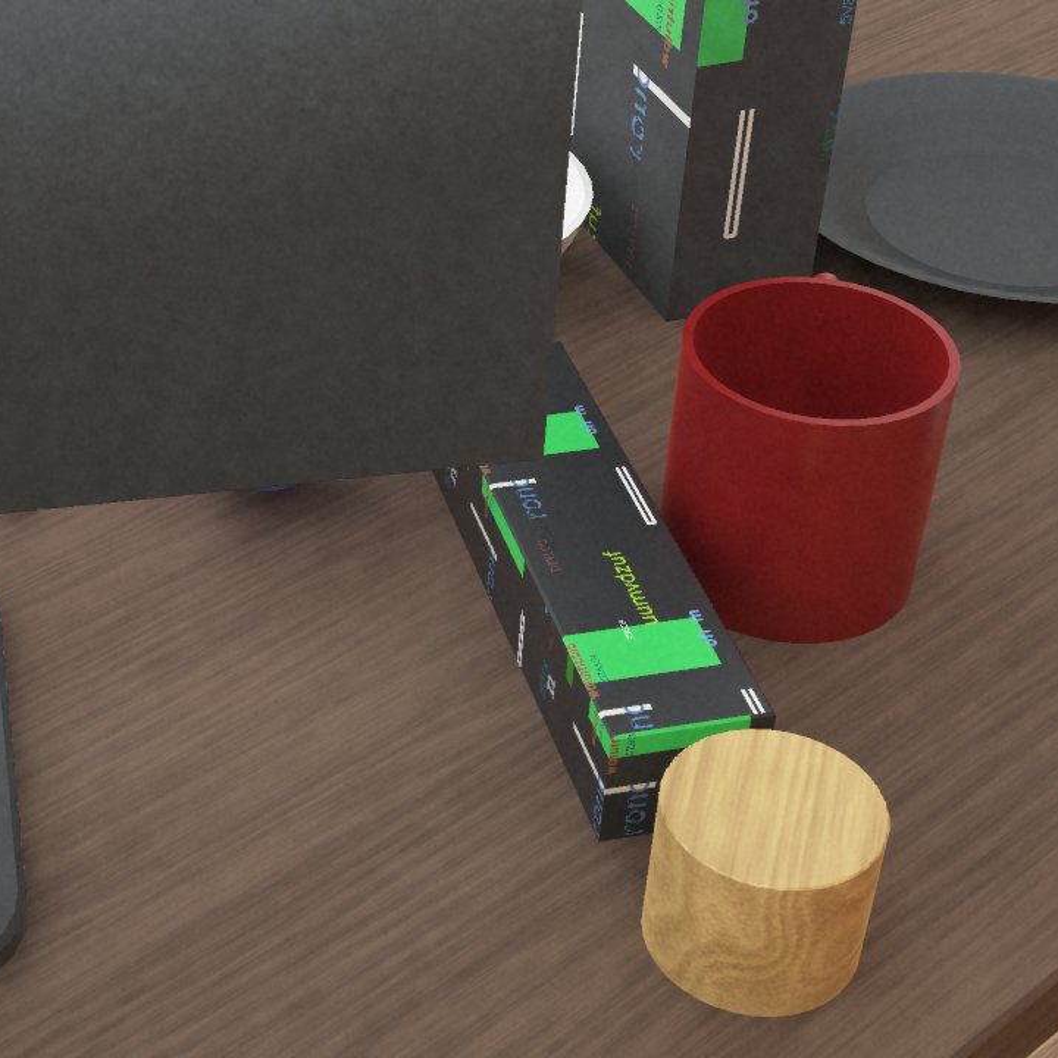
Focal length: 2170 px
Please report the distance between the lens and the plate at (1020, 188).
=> 33.4 inches
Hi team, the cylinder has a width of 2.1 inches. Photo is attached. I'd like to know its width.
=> 2.1 inches
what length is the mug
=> 4.4 inches
